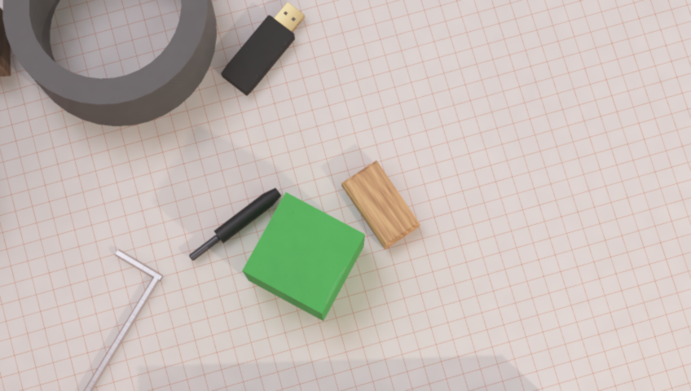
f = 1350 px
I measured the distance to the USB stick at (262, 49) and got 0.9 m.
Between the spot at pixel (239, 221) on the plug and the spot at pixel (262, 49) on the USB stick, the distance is 0.12 m.
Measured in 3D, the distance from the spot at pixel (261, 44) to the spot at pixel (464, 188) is 0.17 m.
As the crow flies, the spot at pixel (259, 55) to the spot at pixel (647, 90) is 0.26 m.
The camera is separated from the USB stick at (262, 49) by 0.9 m.
